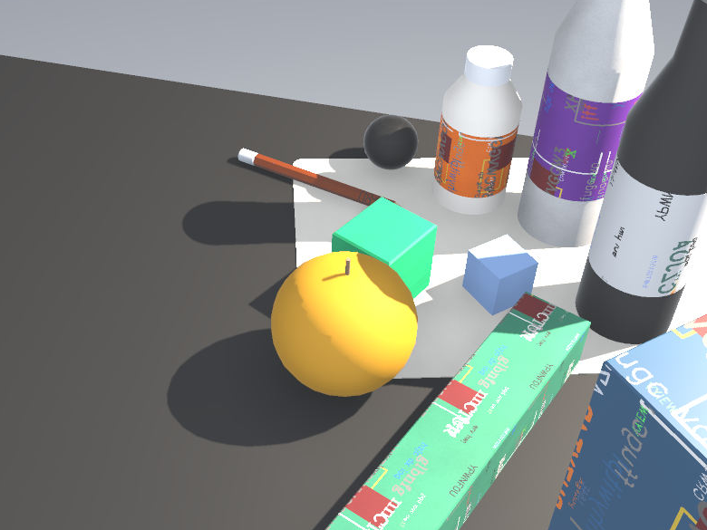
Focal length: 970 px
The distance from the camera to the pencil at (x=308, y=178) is 68.6 cm.
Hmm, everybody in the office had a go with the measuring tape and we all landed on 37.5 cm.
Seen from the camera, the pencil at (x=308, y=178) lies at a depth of 37.5 cm.
